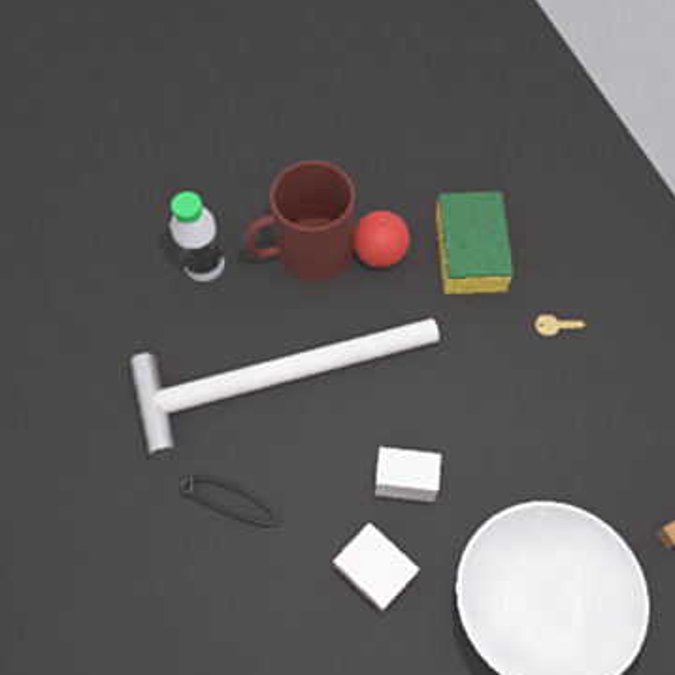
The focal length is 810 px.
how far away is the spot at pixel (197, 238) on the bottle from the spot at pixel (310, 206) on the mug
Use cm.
Close to 15.2 cm.

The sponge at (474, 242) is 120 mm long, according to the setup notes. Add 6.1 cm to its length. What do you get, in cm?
Going by the figure you gave, it's 18.1 cm.

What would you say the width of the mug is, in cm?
10.5 cm wide.

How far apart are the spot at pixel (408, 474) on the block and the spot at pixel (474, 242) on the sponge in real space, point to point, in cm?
It comes to 29.1 cm.

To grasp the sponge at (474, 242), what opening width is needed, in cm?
8 cm

